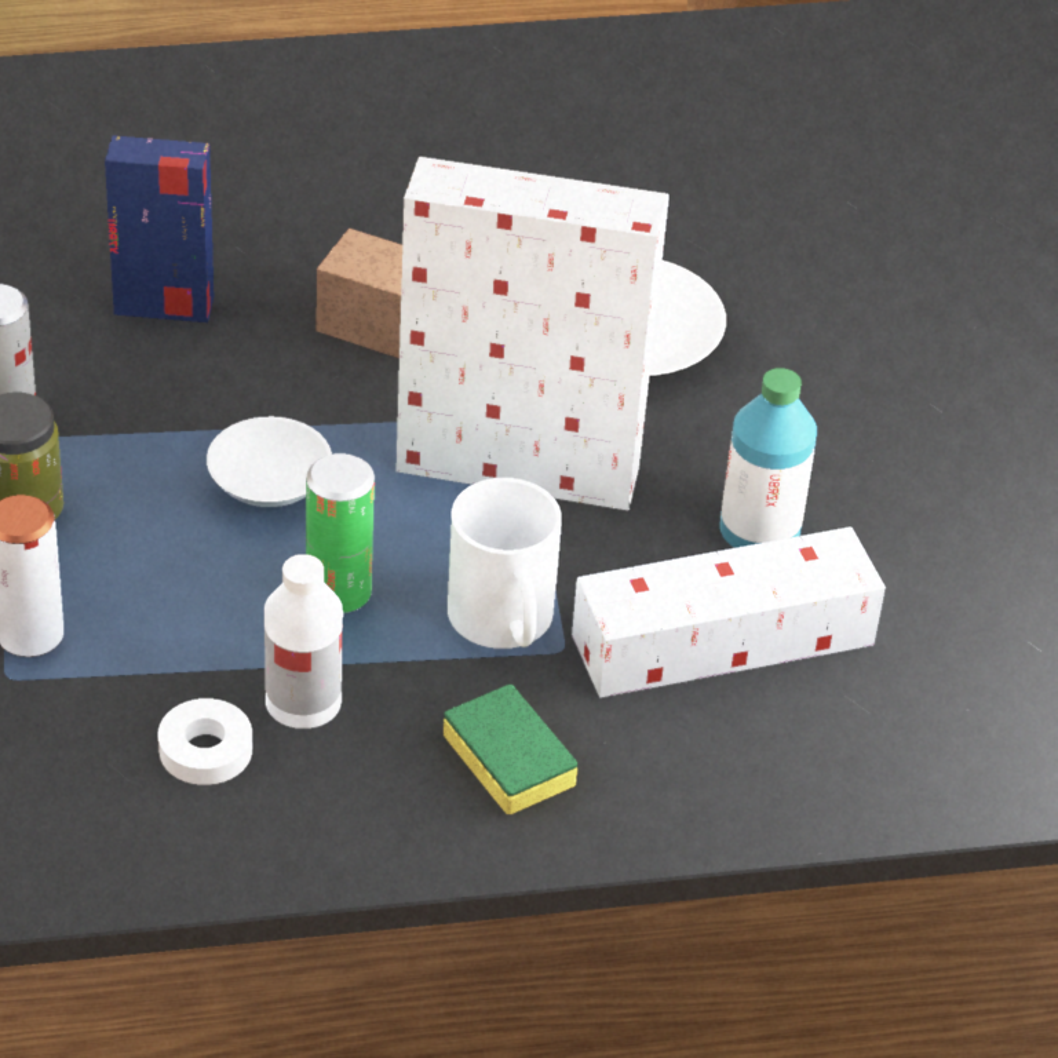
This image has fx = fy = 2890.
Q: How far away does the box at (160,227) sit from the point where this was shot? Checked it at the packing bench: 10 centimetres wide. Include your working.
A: True size = 10.0 cm (as stated)
Endpoints: (109, 230), (211, 227)
Size in pixels = √((211 − 109)² + (230 − 227)²) = 102 px
Distance from the camera = focal length × true size / size in pixels = 2890 × 10.0 / 102 = 283.3 cm
